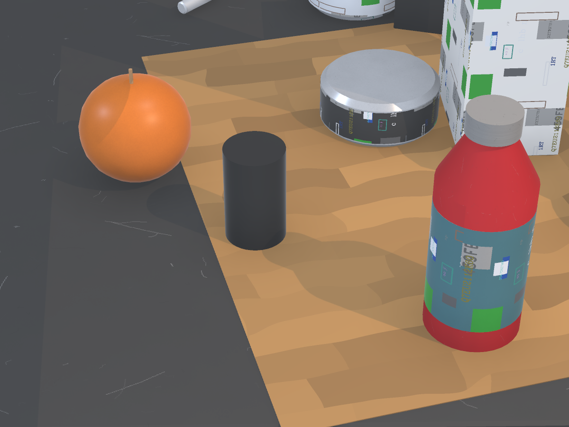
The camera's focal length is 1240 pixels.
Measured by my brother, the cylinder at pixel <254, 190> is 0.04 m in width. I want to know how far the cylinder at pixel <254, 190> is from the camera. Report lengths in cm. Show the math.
Real size ~ 4.0 cm (given)
Edge pixels: (224, 190), (285, 190)
Apparent size = 285 - 224 = 61 px
Depth = focal length * real size / apparent size = 1240 * 4.0 / 61 = 81.3 cm
